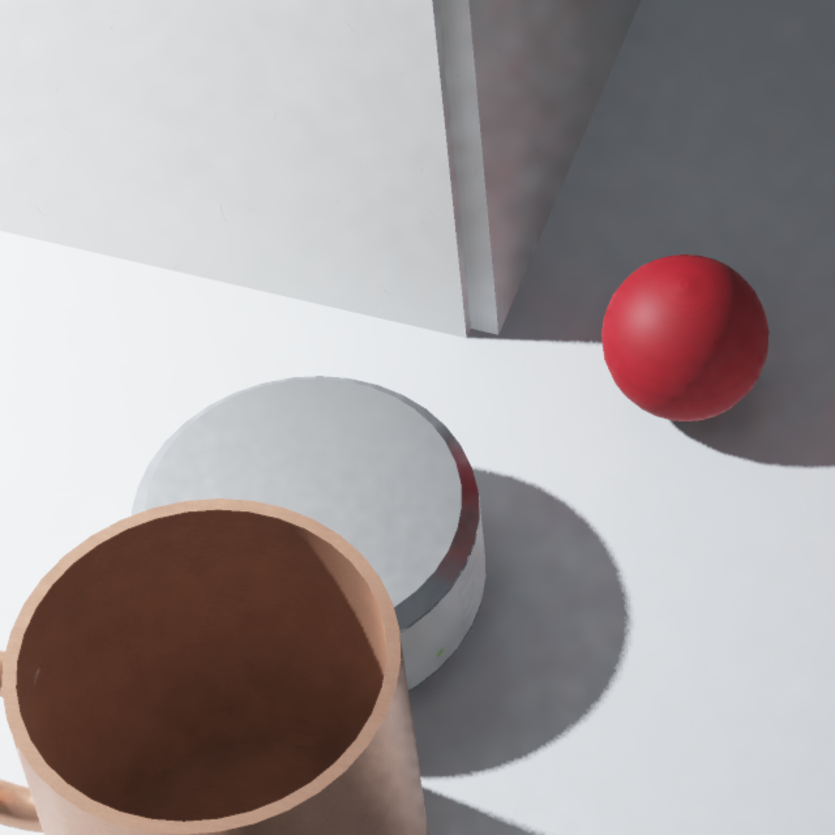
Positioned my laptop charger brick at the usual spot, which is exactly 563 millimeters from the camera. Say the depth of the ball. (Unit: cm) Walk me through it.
Actual span ≈ 4.2 cm
Edge pixels: (602, 337), (767, 337)
Span in the image = 767 - 602 = 165 px
Focal length ≈ 3310 px
Depth = focal length * actual span / span in the image = 3310 * 4.2 / 165 = 84.3 cm
